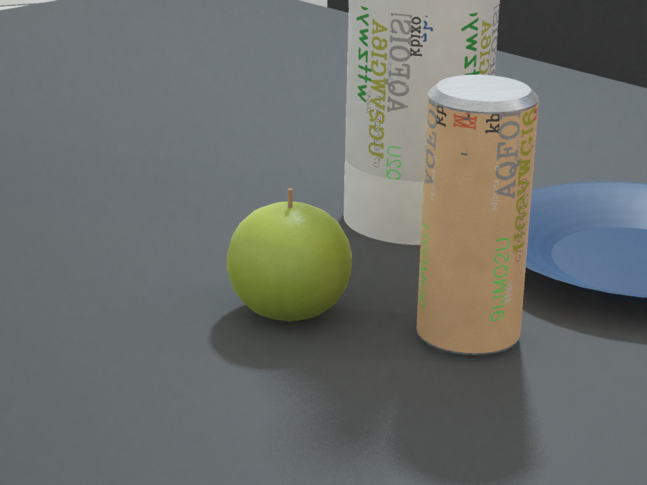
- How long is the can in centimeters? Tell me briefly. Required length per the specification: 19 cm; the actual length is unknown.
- The longest visible dimension of the can is 14 cm.
